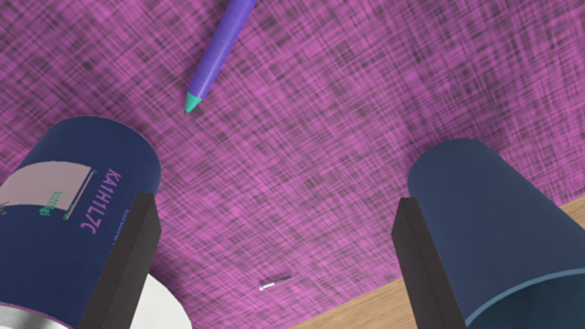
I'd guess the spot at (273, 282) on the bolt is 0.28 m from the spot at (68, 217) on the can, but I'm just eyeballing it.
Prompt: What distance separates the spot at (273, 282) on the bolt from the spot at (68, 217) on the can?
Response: 0.179 m

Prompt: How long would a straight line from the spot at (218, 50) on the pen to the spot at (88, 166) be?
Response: 0.079 m

